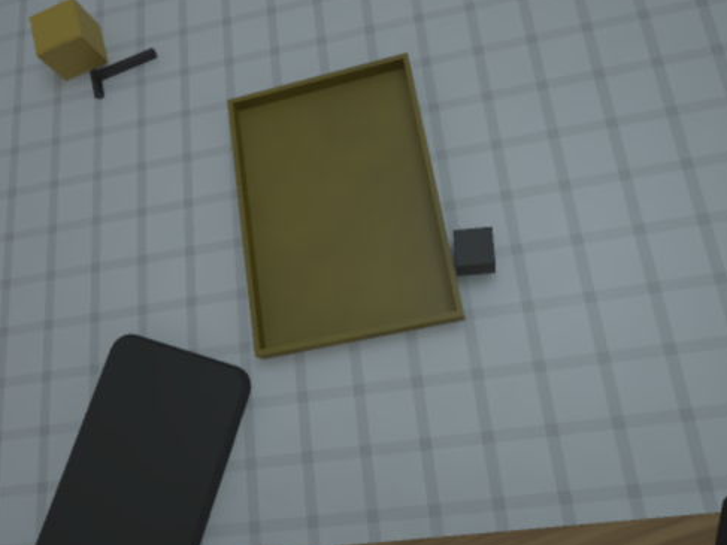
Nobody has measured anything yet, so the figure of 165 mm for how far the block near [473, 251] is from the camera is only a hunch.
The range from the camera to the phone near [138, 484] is 295 mm.
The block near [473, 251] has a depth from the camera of 282 mm.
